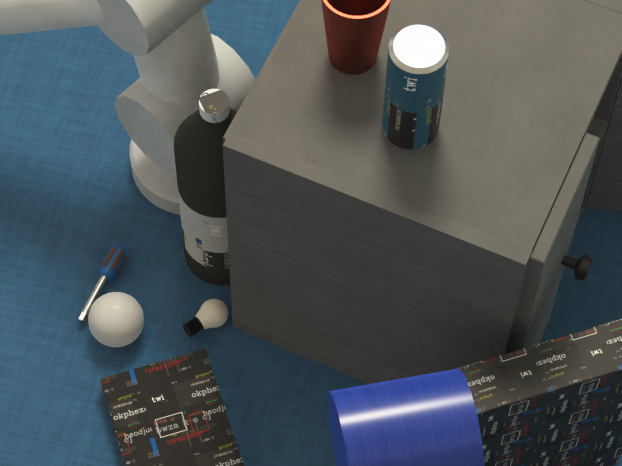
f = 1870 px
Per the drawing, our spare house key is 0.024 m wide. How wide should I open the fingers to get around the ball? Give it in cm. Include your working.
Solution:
Depth ≈ 202.4 cm
Edge pixels: (88, 319), (143, 319)
Apparent size = 143 - 88 = 55 px
Real size = depth · apparent size / focal length = 202.4 · 55 / 1870 = 6.0 cm
